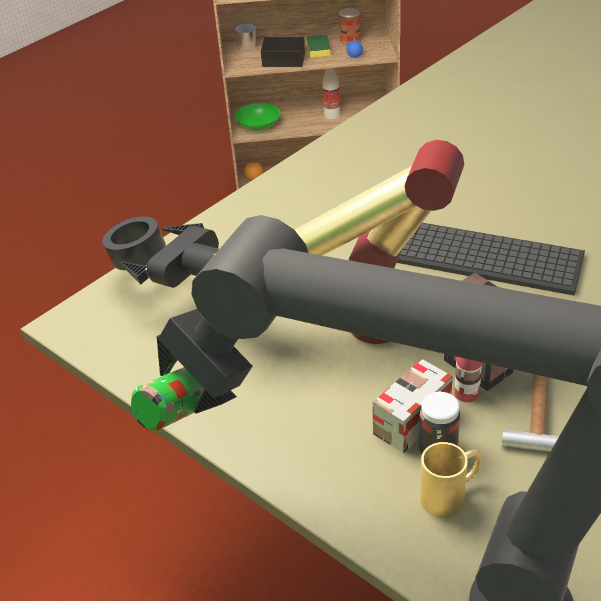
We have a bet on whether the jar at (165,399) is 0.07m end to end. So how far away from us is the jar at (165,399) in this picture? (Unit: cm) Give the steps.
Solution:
Real size ≈ 9.5 cm
Edge pixels: (133, 415), (199, 384)
Apparent size = √((199 − 133)² + (415 − 384)²) = 73 px
Focal length ≈ 950 px
Depth = focal length × real size / apparent size = 950 × 9.5 / 73 = 123.6 cm
